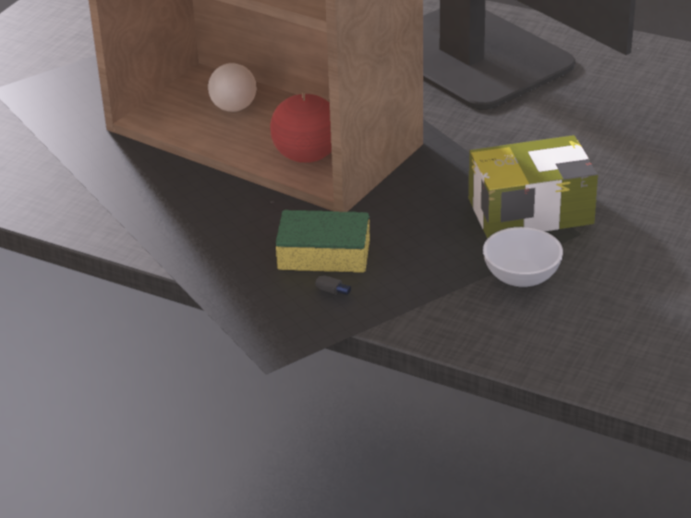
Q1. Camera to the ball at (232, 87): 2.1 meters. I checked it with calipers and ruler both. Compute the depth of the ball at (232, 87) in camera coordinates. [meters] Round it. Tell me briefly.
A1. 2.1 meters.

